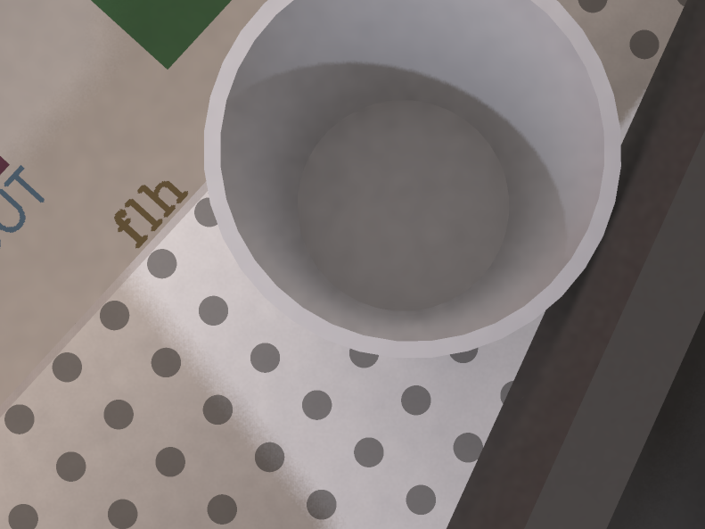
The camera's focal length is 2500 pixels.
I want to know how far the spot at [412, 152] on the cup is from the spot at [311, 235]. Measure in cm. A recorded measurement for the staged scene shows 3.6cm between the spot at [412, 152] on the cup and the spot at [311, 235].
3.6
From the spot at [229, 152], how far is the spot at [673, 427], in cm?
17.5
